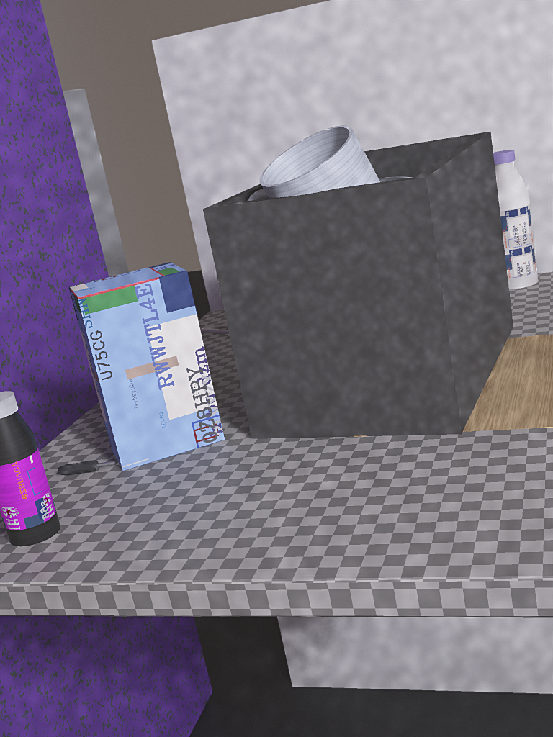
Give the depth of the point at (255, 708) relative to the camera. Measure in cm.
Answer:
161.1 cm
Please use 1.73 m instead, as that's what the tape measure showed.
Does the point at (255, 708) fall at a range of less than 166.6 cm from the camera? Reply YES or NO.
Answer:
NO
